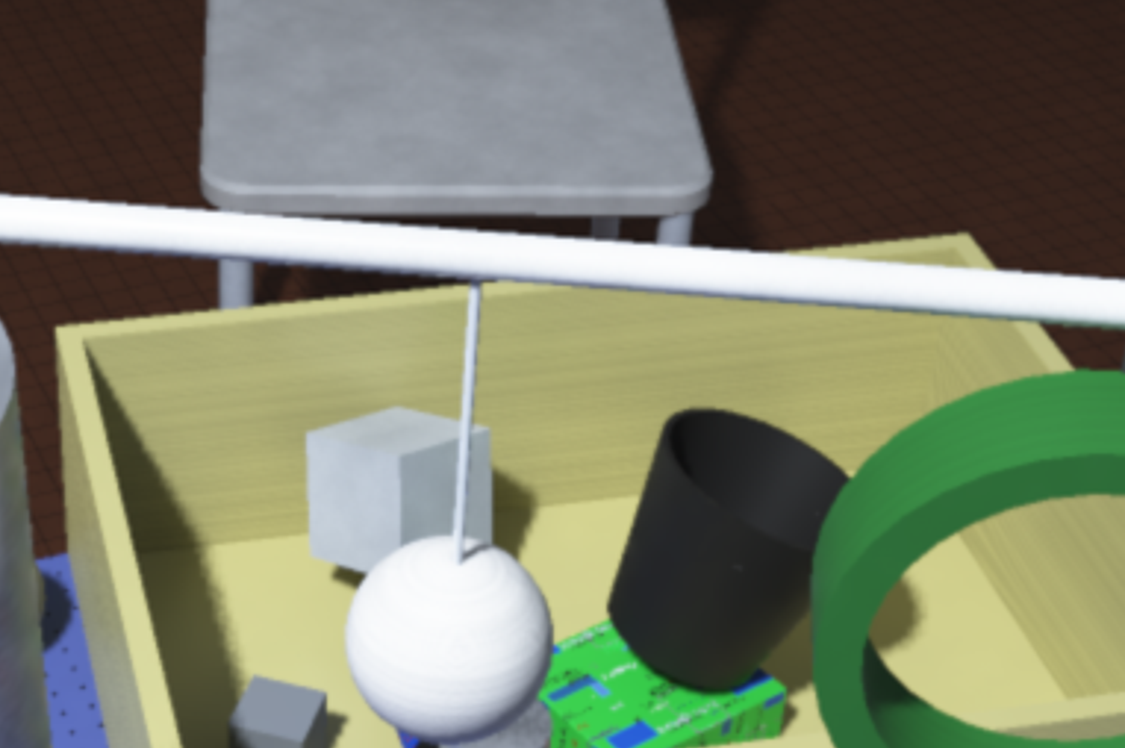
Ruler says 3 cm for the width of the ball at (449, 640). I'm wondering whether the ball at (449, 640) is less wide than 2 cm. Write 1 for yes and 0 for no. 0
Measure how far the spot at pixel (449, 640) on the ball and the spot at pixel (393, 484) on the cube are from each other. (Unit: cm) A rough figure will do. ~43 cm.
